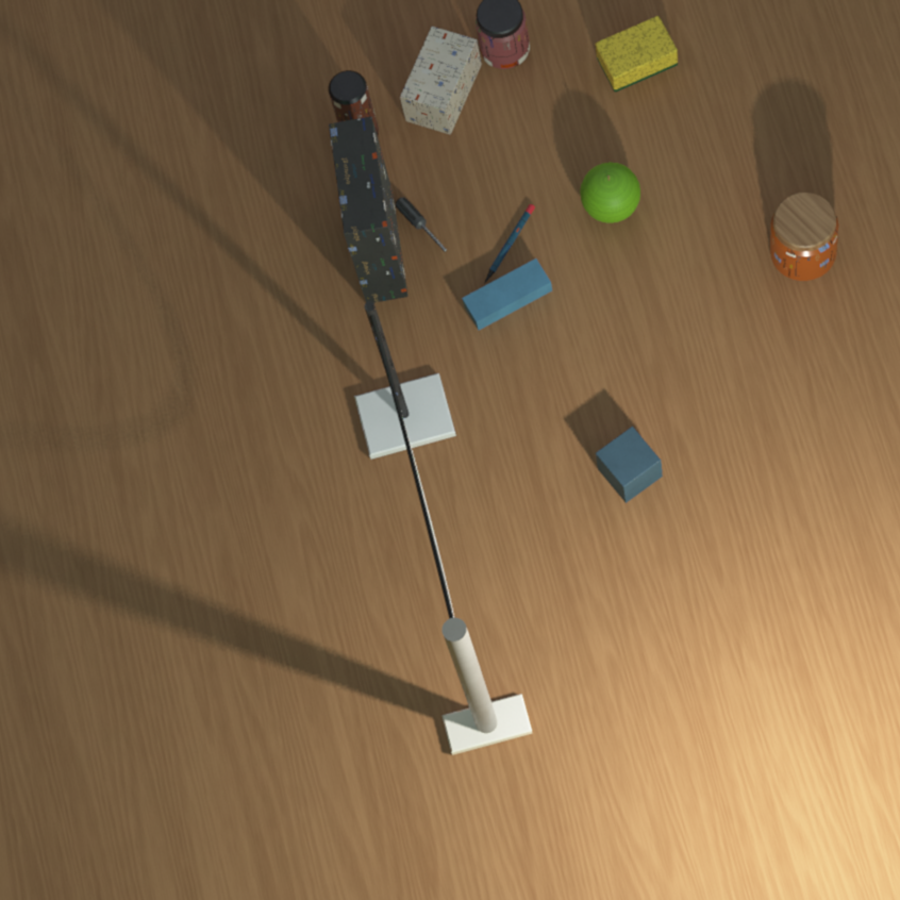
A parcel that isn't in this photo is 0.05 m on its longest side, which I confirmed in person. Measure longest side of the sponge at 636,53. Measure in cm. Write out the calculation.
Distance ≈ 363.3 cm
Edges: (602, 68), (671, 39)
Size in pixels = sqrt((671 - 602)^2 + (68 - 39)^2) = 75 px
Focal length ≈ 2630 px
Real size = distance * size in pixels / focal length = 363.3 * 75 / 2630 = 10.4 cm
